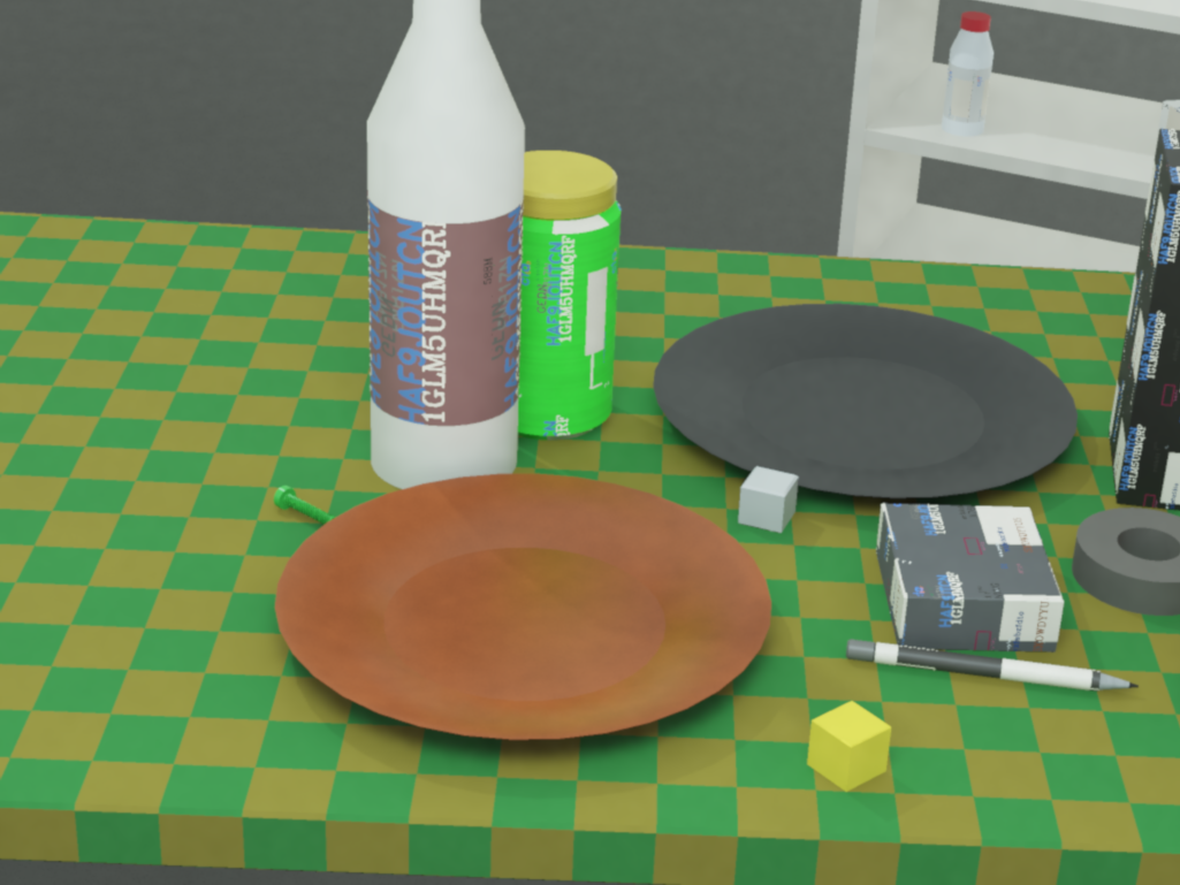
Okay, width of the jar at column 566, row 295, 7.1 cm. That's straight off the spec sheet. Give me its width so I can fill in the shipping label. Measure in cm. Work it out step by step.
Real span ~ 7.1 cm, as given
There's nothing to calculate: the width is 7.1 cm.
